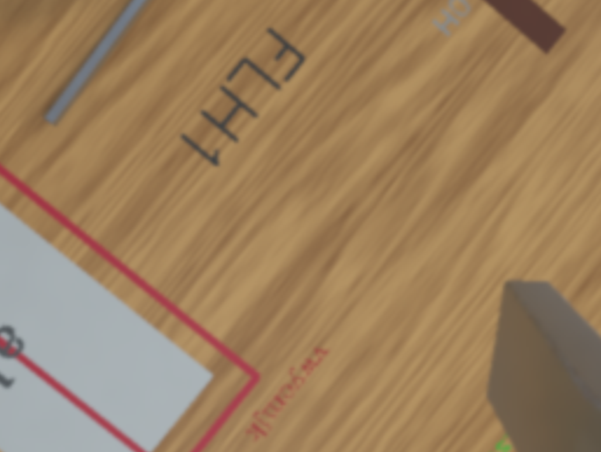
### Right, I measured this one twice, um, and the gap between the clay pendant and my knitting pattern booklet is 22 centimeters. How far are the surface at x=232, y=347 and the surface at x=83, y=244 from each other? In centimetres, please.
7.5

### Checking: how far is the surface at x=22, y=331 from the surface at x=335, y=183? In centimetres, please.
14.2

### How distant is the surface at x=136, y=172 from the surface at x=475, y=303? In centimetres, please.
15.1

